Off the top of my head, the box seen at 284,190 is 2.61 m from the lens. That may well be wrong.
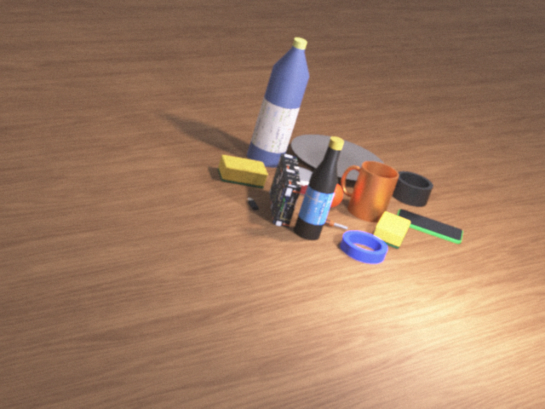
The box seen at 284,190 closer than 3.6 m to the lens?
Yep
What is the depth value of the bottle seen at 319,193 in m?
3.09
